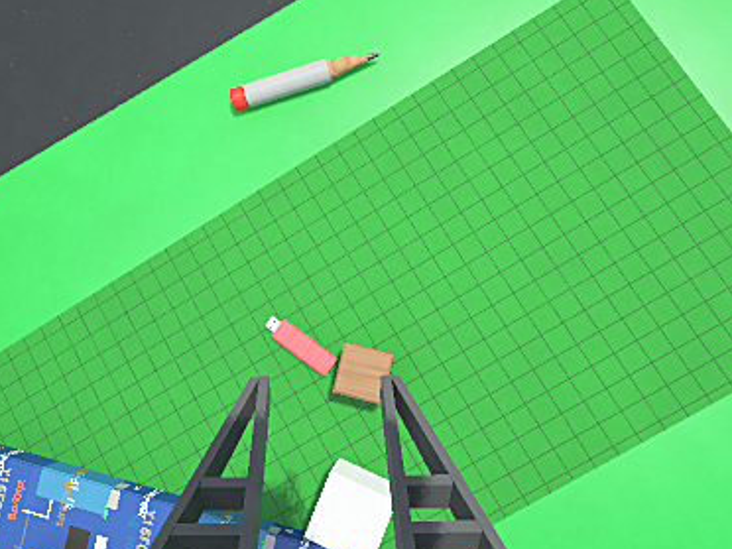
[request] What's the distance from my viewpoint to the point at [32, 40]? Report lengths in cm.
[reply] approximately 122.4 cm
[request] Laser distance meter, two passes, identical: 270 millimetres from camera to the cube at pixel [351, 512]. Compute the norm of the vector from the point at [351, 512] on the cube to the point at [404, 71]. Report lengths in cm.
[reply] approximately 23.7 cm
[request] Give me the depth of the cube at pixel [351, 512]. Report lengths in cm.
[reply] 27 cm
